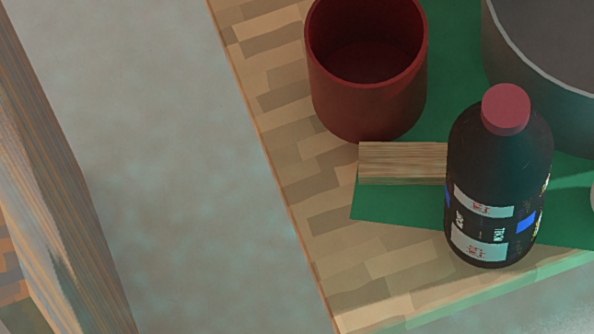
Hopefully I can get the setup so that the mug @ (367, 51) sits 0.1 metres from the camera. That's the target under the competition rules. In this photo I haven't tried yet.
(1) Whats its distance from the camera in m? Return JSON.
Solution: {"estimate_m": 1.33}
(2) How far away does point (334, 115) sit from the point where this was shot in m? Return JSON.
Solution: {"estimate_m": 1.27}
